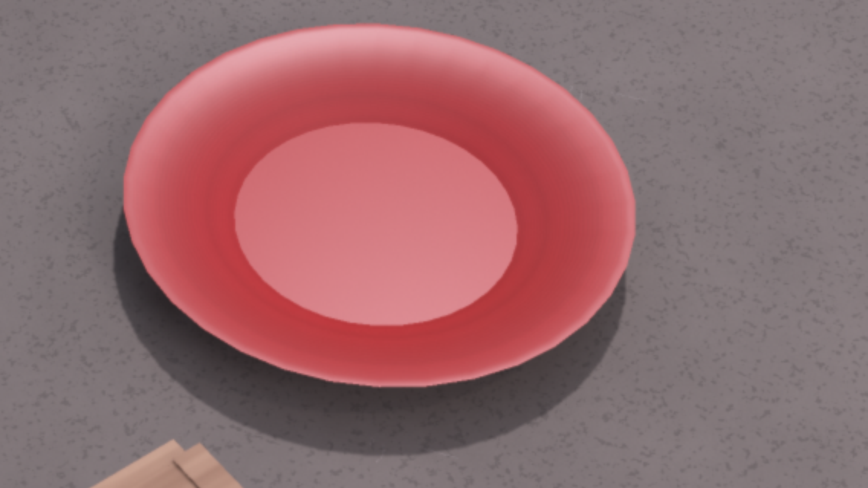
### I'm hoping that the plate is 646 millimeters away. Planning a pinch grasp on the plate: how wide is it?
153 millimeters

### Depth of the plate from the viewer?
640 millimeters

